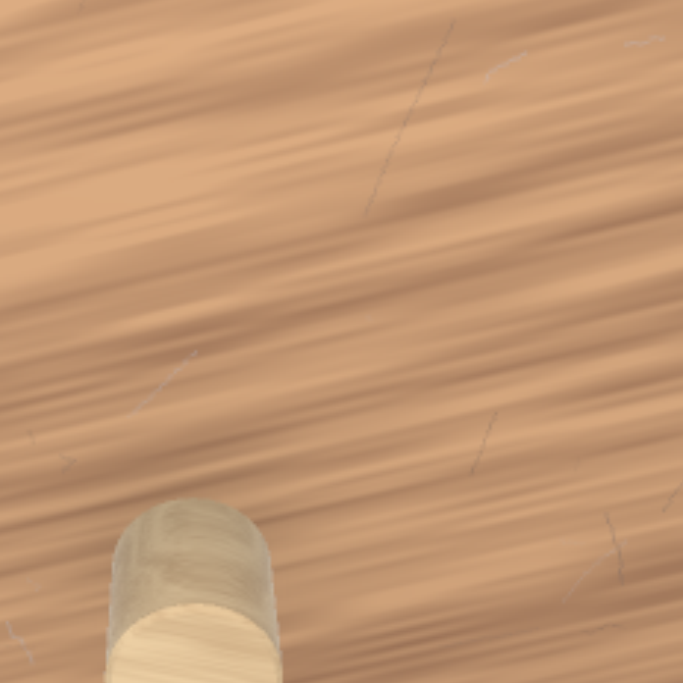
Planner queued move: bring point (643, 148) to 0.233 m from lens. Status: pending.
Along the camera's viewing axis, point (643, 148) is 0.205 m out.
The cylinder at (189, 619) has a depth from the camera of 0.196 m.
